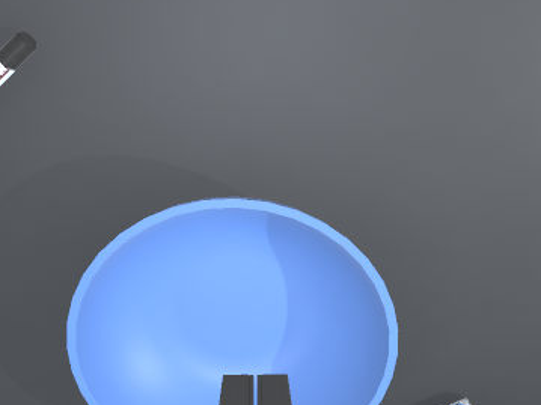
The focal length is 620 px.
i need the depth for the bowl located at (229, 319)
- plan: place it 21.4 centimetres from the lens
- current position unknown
That's 23.9 centimetres.
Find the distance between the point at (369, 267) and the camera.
It's 20 centimetres away.
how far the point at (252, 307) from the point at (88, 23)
It's about 11.8 centimetres.
